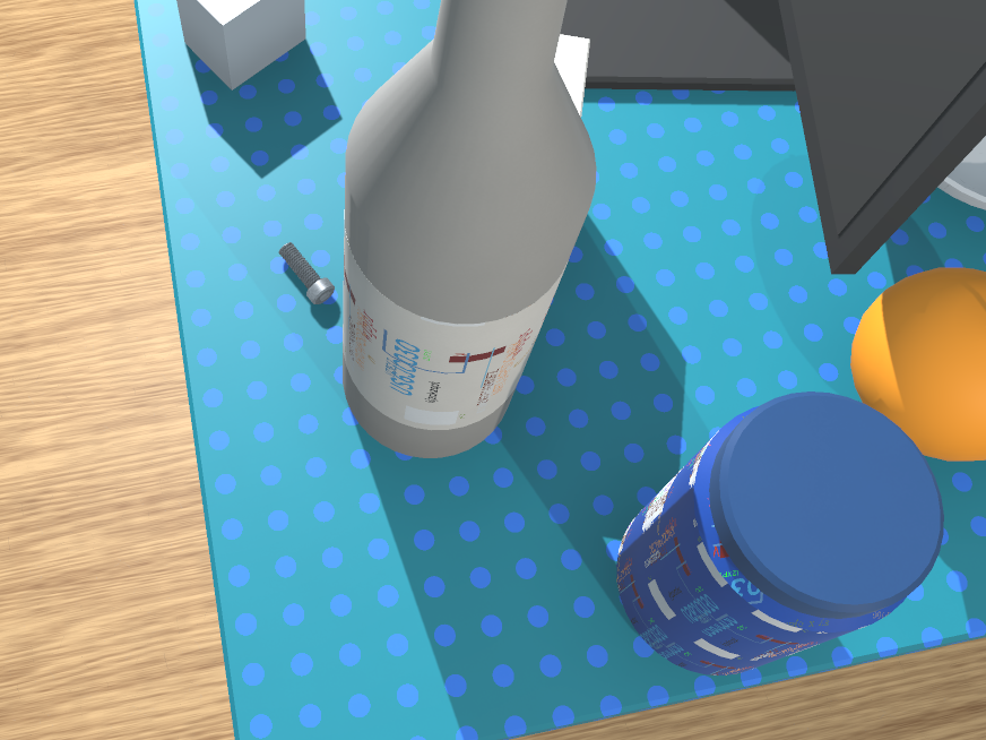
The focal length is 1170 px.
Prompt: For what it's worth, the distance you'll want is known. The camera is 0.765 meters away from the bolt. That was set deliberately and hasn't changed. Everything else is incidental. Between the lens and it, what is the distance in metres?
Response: 0.765 meters.

